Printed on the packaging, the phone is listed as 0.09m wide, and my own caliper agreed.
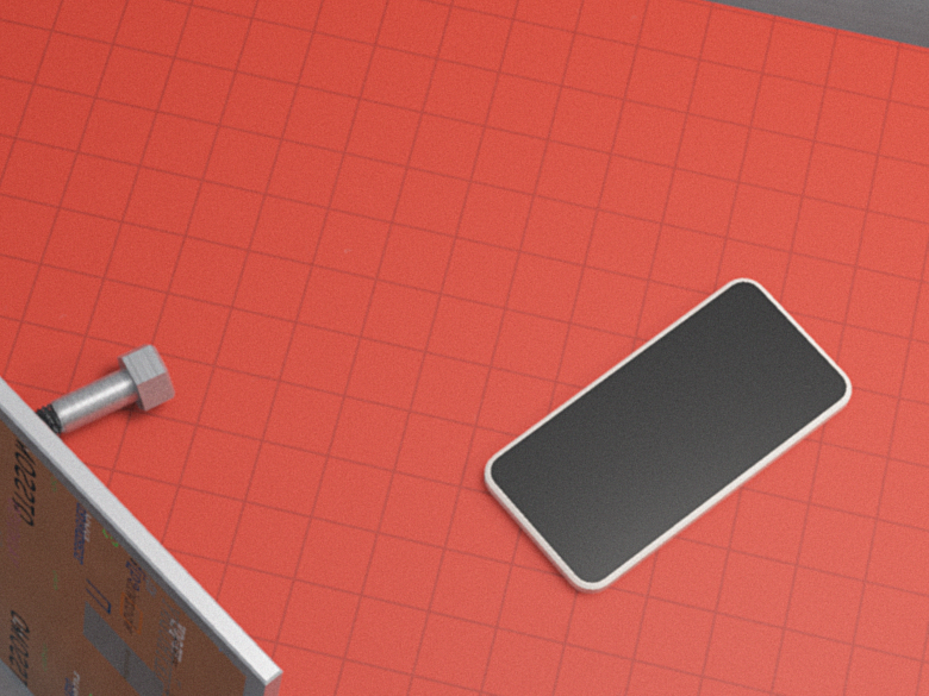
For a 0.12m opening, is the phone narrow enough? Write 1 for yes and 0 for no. 1
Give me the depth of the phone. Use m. 1.63m
